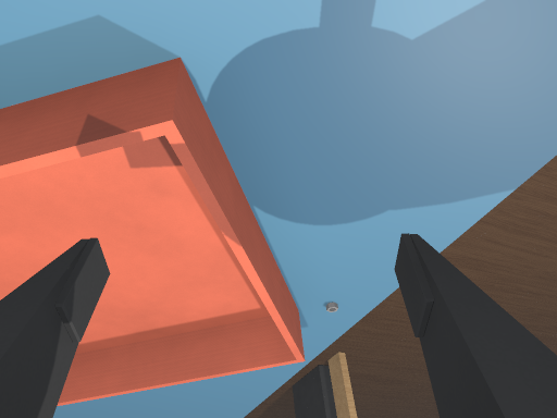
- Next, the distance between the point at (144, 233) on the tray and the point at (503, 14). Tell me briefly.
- Roughly 0.24 metres in a straight line.
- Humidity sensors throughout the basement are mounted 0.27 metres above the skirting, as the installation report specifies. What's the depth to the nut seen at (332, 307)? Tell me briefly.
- Approximately 0.39 metres.
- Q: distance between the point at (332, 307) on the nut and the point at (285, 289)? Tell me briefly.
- ~0.06 metres
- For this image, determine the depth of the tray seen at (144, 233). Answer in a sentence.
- The camera is 0.3 metres from the tray seen at (144, 233).
